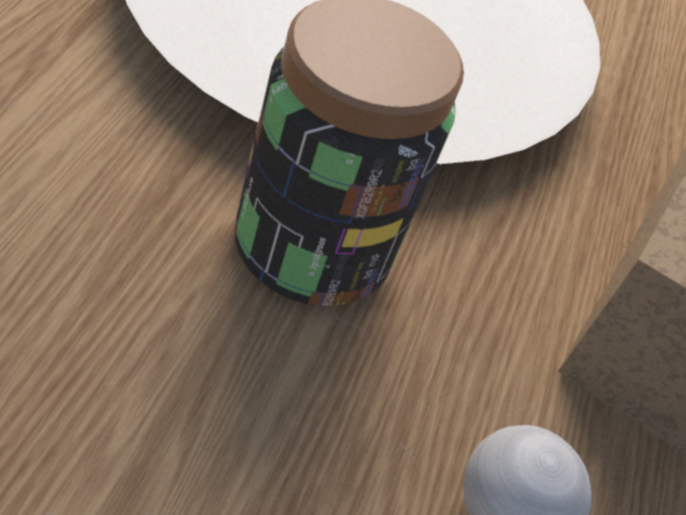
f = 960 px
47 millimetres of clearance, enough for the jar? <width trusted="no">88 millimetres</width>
no

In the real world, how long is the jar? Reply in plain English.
Roughly 123 millimetres at its longest.

